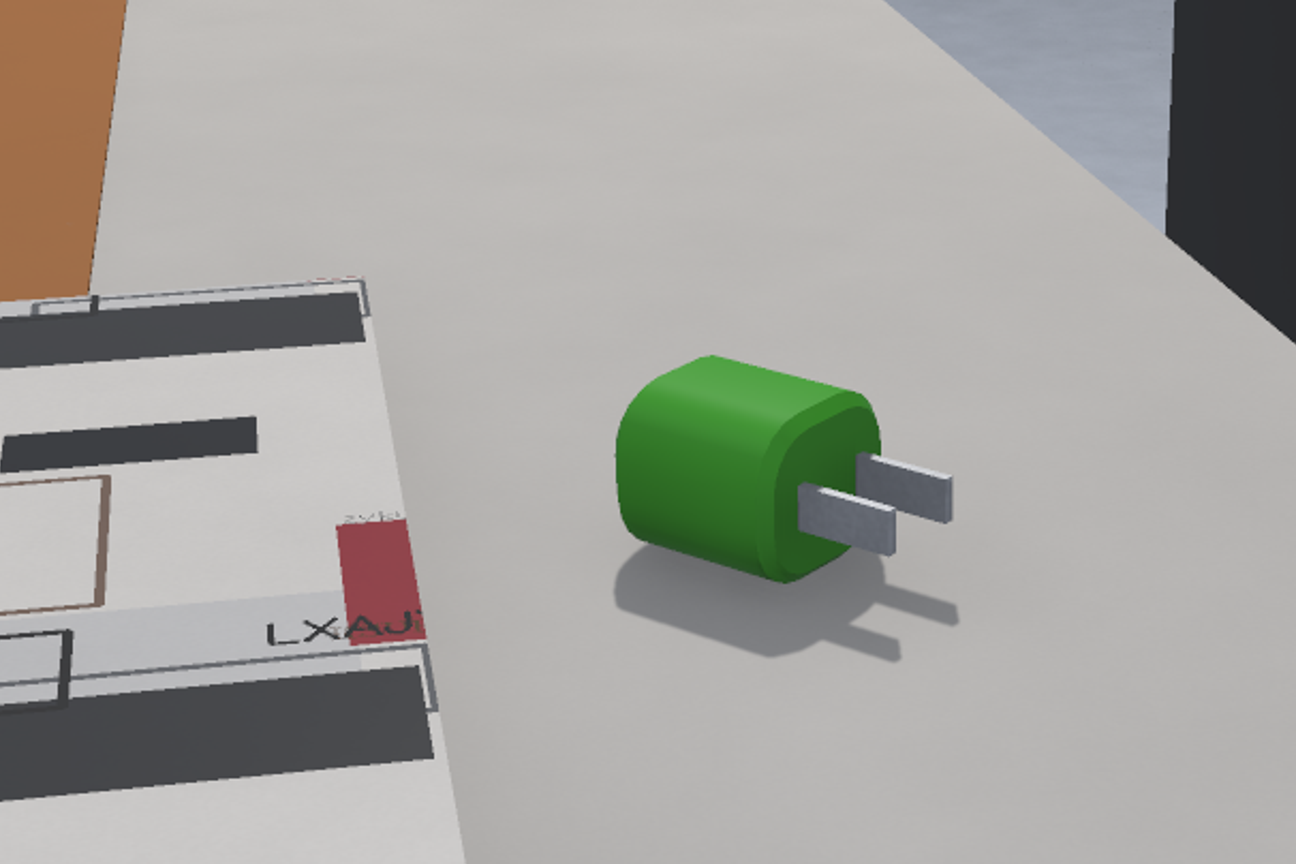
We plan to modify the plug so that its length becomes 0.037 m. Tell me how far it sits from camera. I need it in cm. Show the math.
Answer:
Physical size ≈ 4.5 cm
Endpoints: (617, 435), (950, 521)
Apparent size = √((950 - 617)² + (521 - 435)²) = 344 px
Focal length ≈ 2960 px
Depth = focal length · physical size / apparent size = 2960 · 4.5 / 344 = 38.7 cm
